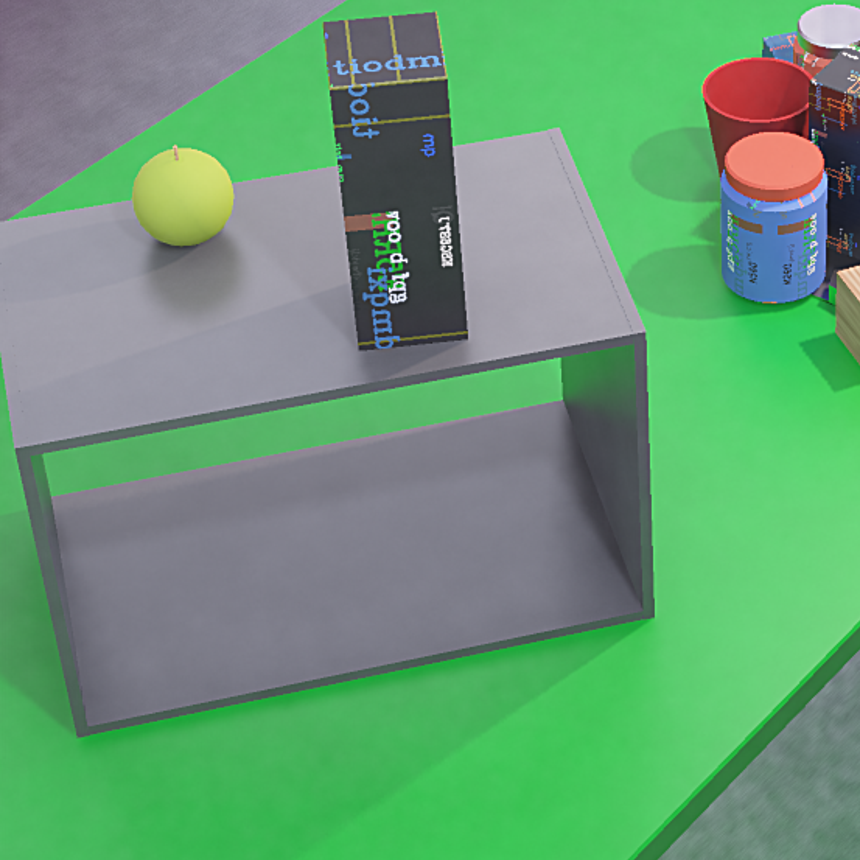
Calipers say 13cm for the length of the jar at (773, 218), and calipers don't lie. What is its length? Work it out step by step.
Real size = 13.0 cm (as stated)
Answer: 13.0 cm
